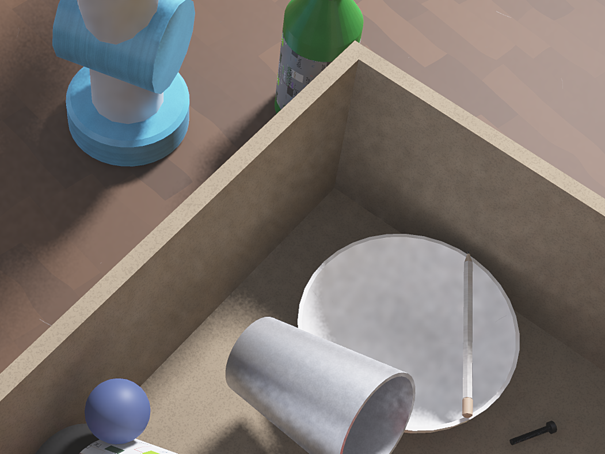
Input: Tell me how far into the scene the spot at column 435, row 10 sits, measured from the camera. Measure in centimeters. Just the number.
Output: 120
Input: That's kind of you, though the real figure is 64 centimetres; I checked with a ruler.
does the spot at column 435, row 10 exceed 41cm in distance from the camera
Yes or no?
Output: Yes
